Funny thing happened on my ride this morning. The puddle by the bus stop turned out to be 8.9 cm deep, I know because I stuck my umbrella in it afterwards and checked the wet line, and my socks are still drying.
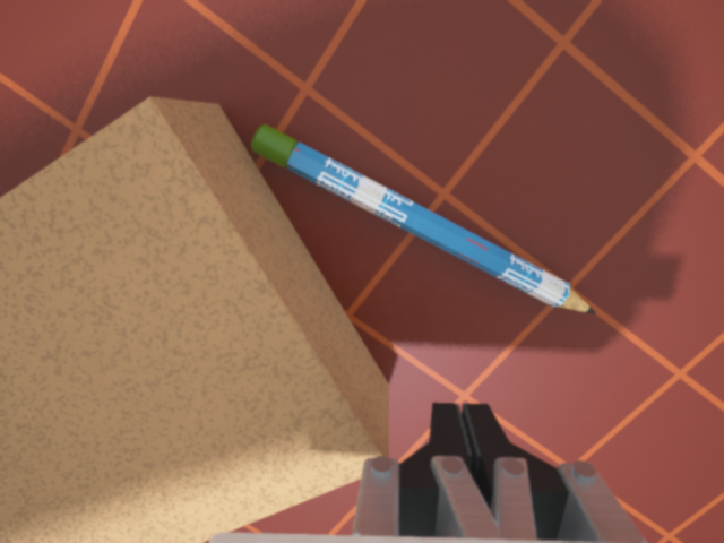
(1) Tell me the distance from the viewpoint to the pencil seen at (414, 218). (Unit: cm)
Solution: Approximately 15.1 cm.
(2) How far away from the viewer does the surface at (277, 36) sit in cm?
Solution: Approximately 14.4 cm.
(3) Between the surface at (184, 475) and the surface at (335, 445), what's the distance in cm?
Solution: Approximately 5.1 cm.
